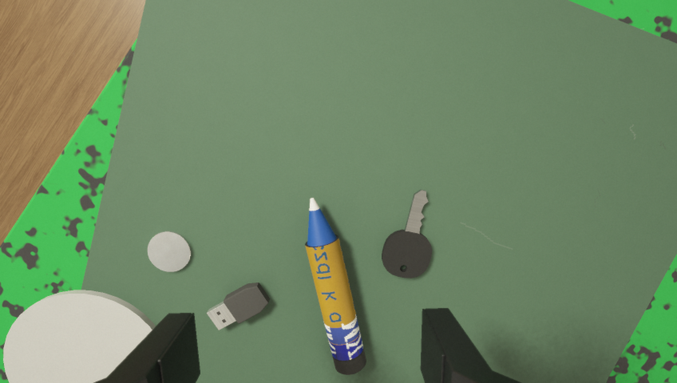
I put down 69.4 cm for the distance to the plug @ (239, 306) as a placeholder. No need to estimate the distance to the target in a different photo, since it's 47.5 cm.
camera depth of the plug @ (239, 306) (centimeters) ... 20.2
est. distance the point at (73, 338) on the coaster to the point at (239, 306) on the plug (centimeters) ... 9.5
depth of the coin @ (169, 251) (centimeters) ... 20.1
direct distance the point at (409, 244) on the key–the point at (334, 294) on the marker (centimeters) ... 4.7
